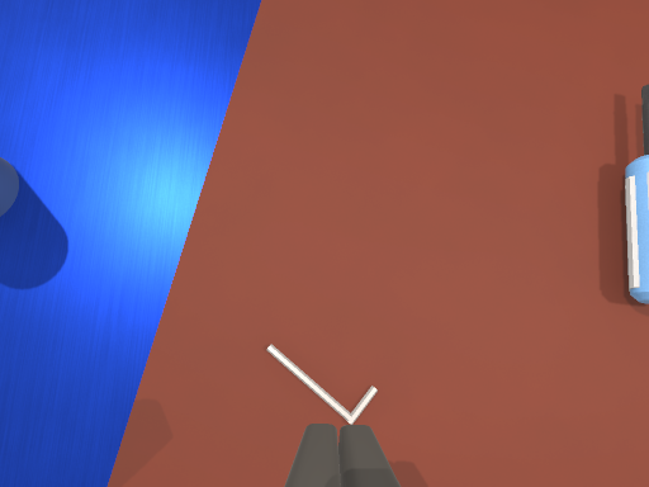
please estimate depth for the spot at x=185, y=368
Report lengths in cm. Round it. 17
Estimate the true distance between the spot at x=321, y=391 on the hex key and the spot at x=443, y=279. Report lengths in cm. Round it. 7
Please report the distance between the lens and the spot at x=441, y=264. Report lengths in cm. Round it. 19
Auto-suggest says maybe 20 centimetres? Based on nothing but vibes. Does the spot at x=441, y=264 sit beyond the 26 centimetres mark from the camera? nope
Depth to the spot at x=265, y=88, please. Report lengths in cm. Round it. 20
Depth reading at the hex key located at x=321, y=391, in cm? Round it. 17
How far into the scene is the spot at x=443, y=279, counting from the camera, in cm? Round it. 19
